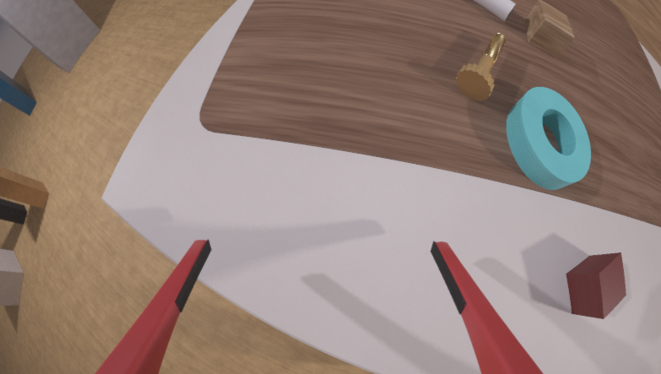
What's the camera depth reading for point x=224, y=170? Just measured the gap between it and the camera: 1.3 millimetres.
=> I think there's been a mix-up: it looks like 145 millimetres, not 1.3 millimetres.
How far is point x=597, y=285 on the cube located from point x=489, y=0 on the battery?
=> 223 millimetres
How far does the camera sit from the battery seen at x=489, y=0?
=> 159 millimetres
